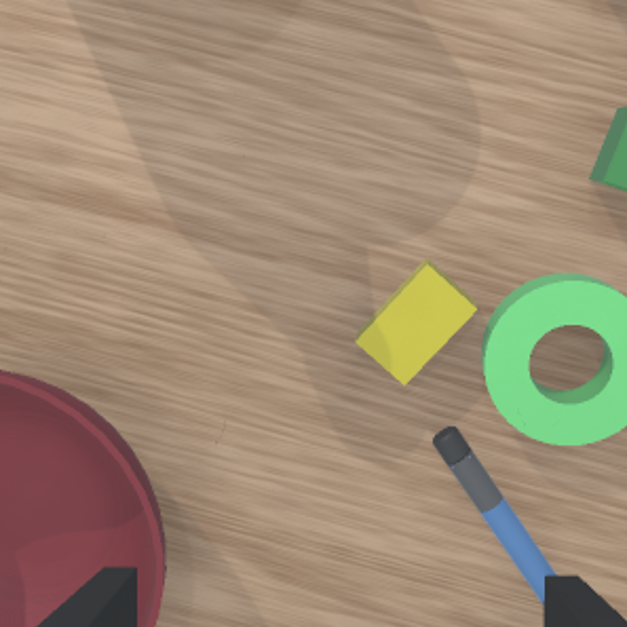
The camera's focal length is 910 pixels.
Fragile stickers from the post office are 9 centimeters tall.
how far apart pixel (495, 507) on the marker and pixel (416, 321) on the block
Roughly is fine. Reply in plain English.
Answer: Straight line: 9 centimeters.
